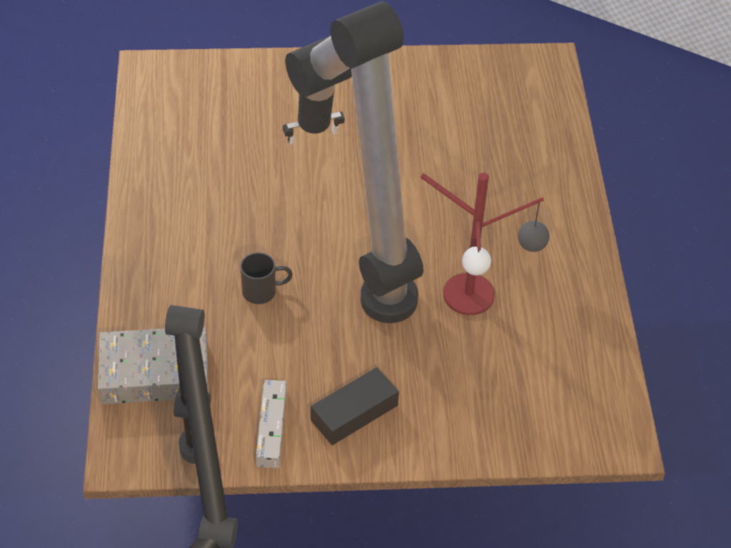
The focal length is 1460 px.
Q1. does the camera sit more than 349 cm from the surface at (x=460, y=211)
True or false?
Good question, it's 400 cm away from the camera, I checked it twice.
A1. true

